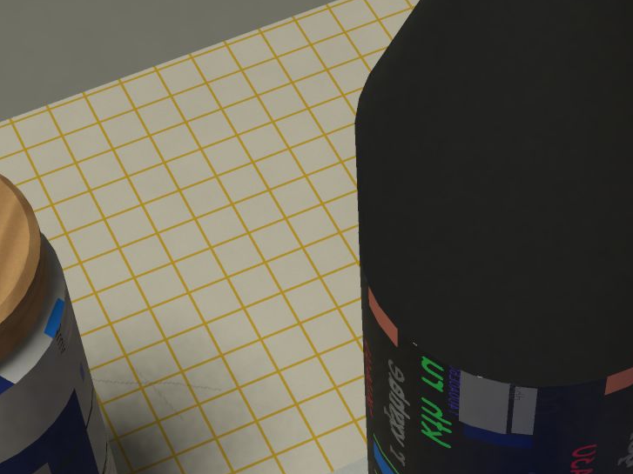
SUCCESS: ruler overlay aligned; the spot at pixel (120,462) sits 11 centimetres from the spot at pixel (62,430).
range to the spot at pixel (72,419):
41 centimetres
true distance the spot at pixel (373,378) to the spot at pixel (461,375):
4 centimetres
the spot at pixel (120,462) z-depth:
51 centimetres
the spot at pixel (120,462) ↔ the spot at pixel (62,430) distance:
11 centimetres
